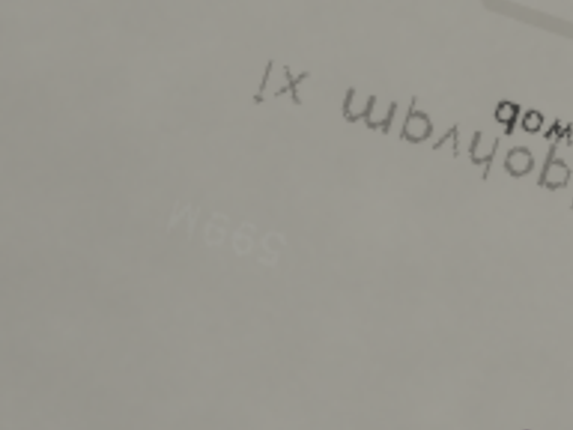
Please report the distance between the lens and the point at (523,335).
approximately 0.14m
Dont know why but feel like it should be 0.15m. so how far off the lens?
approximately 0.14m
